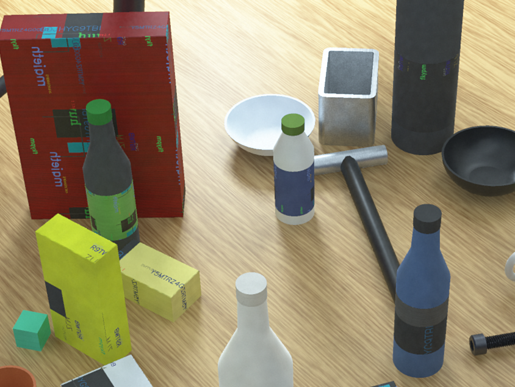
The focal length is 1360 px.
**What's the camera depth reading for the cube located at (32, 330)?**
5.4ft.

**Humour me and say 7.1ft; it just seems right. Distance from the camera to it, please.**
5.4ft.

